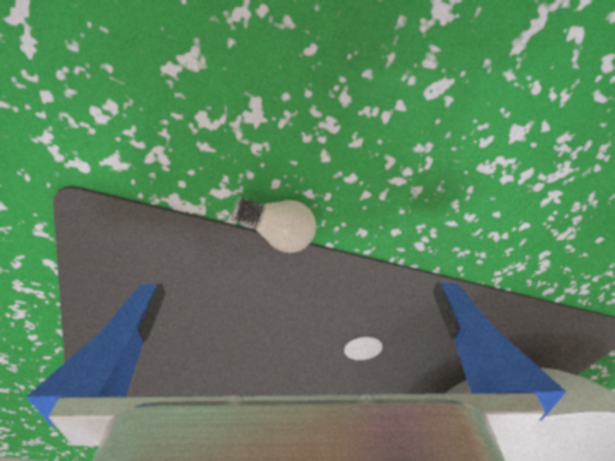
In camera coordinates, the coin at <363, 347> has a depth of 24.6 cm.
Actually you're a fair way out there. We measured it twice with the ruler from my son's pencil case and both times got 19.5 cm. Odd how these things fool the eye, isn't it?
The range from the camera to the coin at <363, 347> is 19.5 cm.
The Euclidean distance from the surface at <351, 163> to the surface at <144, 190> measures 7.5 cm.
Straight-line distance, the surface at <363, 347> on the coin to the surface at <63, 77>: 17.3 cm.
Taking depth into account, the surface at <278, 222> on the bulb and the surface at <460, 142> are 7 cm apart.
